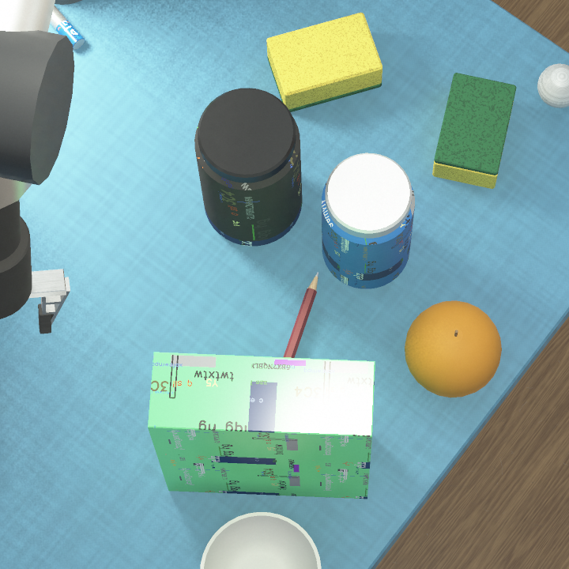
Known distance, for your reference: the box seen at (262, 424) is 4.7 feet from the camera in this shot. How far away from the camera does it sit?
4.7 feet
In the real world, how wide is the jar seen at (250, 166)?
0.3 feet
